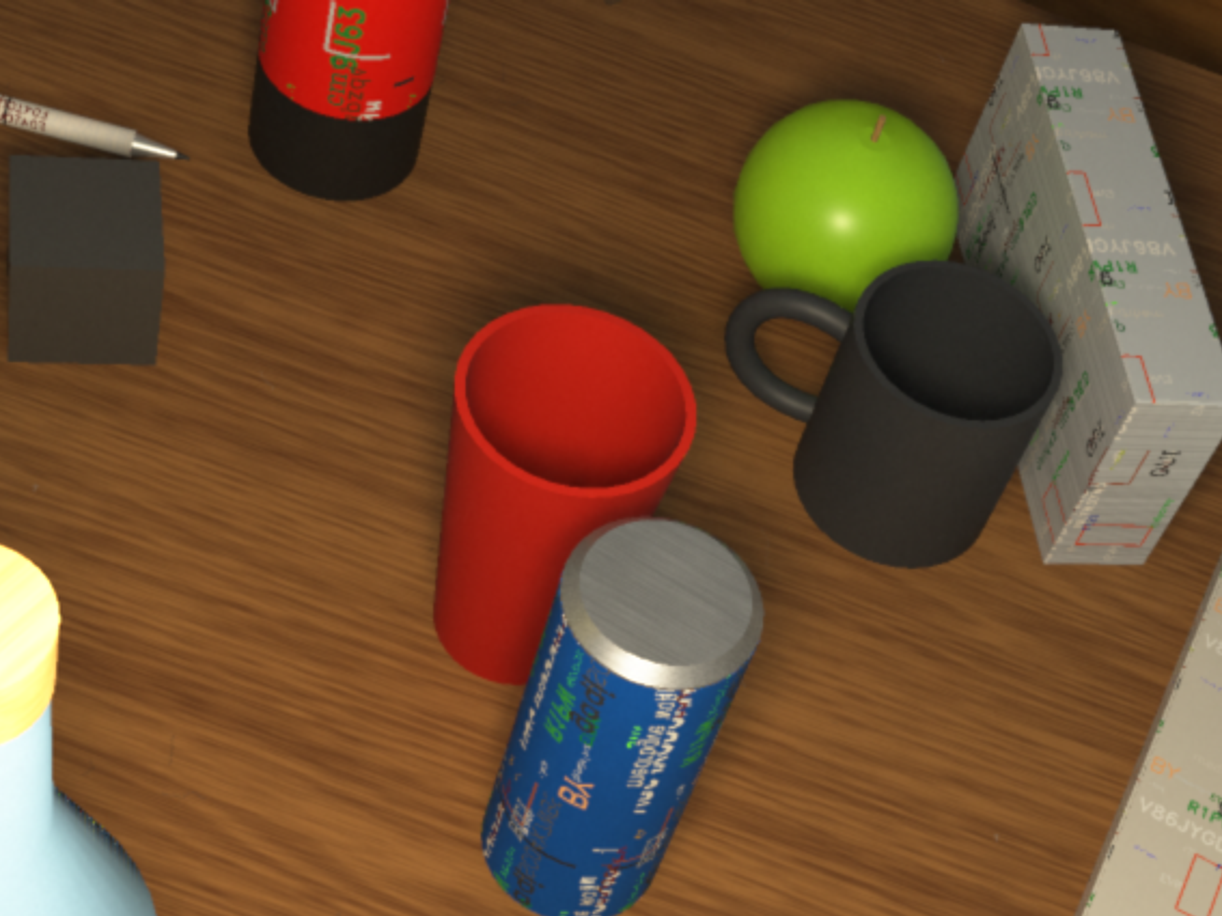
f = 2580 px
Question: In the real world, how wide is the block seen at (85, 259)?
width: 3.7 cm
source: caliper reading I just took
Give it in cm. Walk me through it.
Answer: Physical size = 3.7 cm (as stated)
So the width is 3.7 cm.
